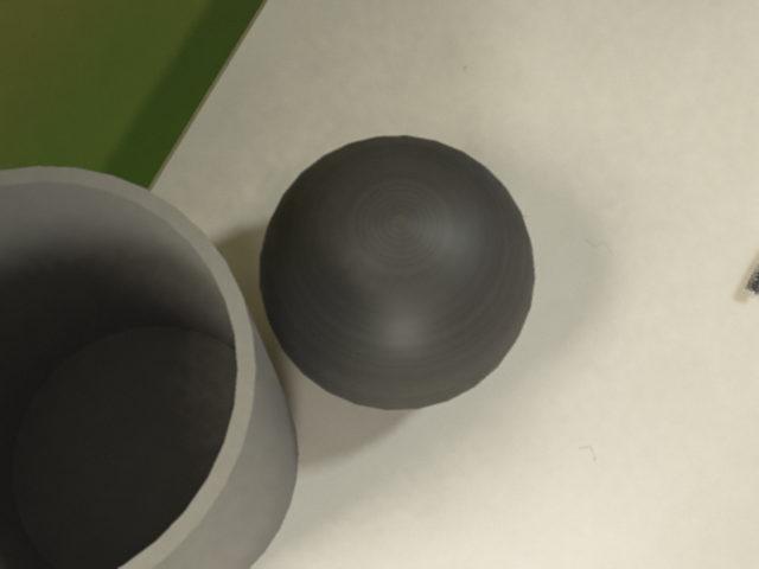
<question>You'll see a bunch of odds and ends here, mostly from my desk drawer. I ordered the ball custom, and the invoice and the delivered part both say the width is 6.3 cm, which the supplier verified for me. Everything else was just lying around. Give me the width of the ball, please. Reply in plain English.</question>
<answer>No need to estimate: it's 6.3 cm.</answer>
